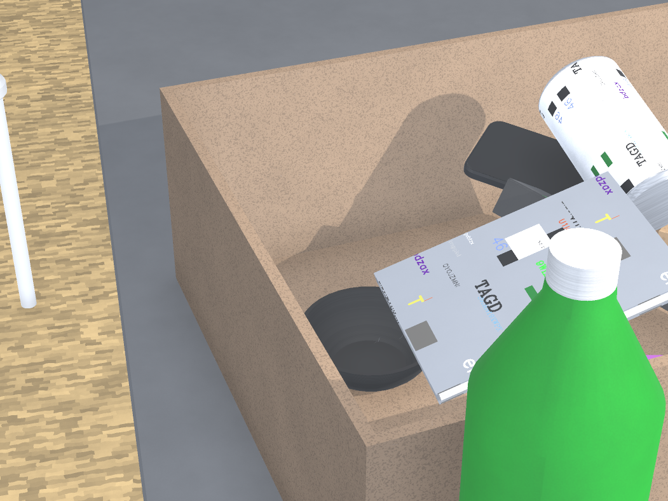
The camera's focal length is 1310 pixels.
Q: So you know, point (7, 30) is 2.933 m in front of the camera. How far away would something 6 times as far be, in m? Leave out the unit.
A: 17.598
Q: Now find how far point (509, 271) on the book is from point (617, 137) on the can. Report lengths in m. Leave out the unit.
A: 0.113
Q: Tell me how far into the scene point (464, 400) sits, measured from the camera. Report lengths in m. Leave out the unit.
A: 0.792
